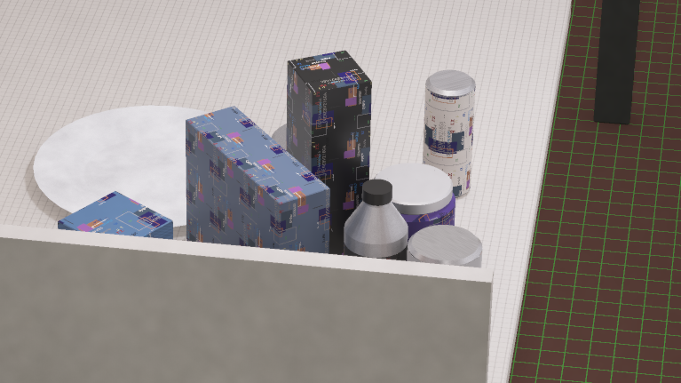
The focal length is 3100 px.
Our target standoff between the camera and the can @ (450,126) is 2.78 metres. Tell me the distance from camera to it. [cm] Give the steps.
Physical span ≈ 11.1 cm
Edge pixels: (446, 174), (451, 70)
Span in the image = √((451 − 446)² + (174 − 70)²) = 104 px
Depth = focal length × physical span ÷ span in the image = 3100 × 11.1 ÷ 104 = 330.9 cm
